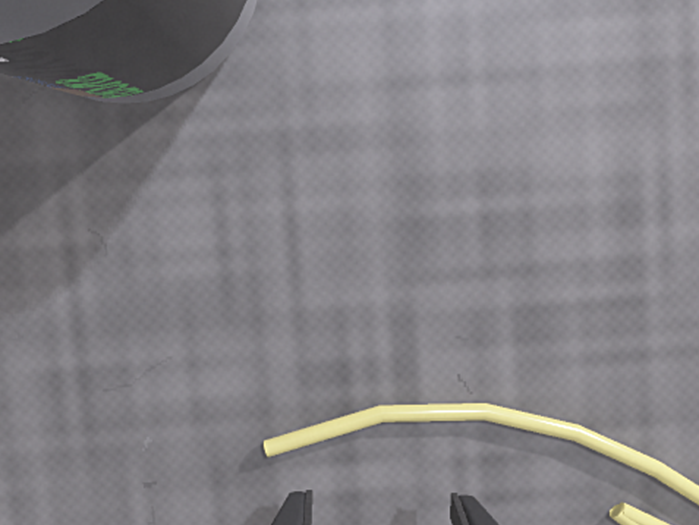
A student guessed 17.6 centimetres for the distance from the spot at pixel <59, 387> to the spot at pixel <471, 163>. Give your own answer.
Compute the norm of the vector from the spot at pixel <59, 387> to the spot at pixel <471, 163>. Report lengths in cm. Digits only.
10
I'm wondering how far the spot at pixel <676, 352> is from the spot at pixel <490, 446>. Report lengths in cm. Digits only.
4.5
